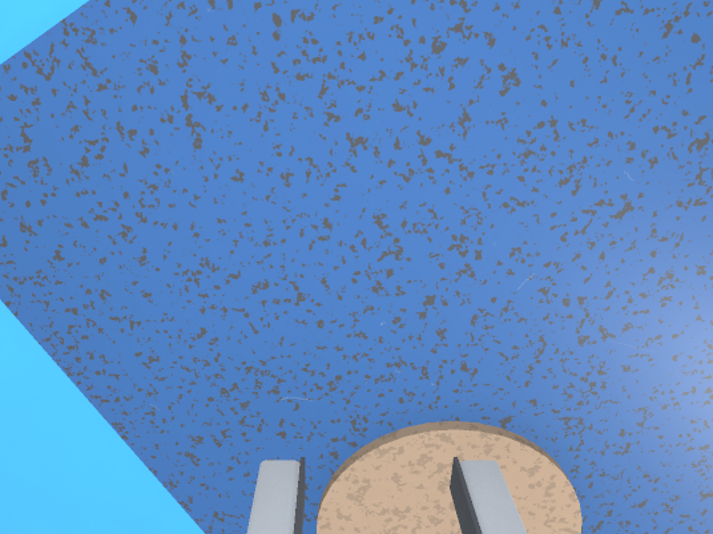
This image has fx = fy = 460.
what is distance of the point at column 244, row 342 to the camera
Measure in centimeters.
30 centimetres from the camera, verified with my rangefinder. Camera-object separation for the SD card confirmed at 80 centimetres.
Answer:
No need to estimate: it's 30 centimetres.
